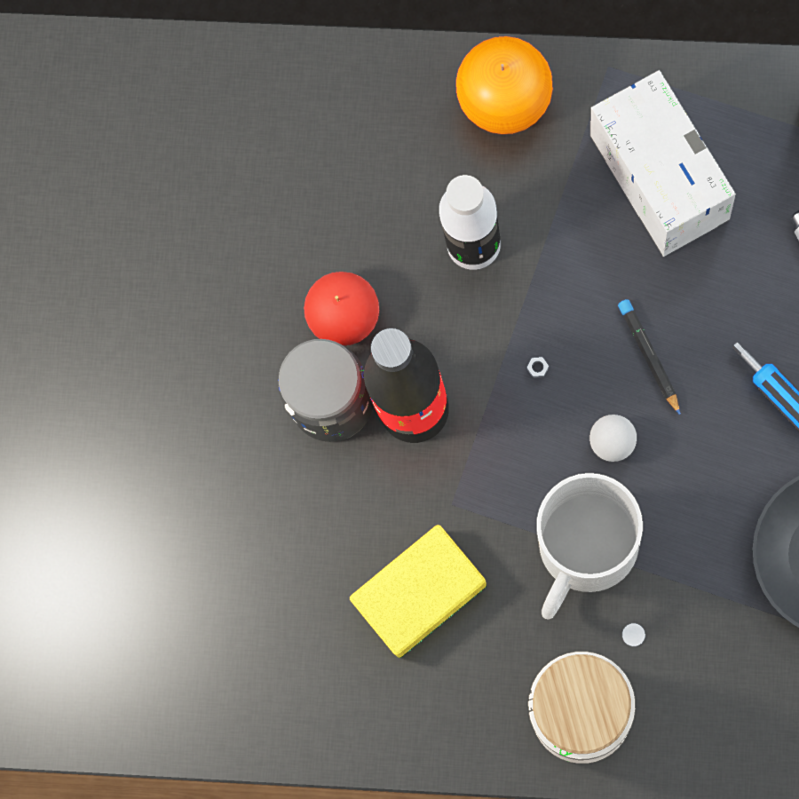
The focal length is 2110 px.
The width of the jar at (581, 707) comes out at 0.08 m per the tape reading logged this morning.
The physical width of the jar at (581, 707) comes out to 0.08 m.
